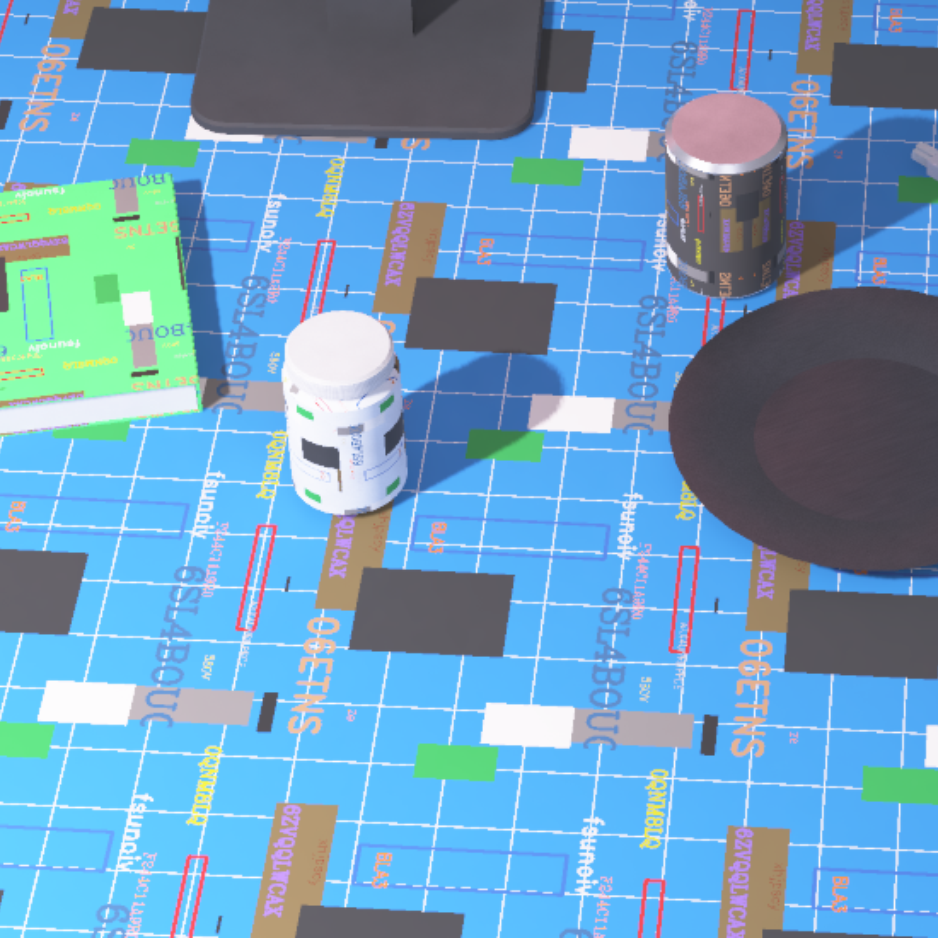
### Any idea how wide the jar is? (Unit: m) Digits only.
0.07

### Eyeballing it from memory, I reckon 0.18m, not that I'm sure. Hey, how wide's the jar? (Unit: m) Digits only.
0.07

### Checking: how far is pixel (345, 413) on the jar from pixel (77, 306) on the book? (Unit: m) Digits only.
0.24

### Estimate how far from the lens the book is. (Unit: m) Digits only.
2.5

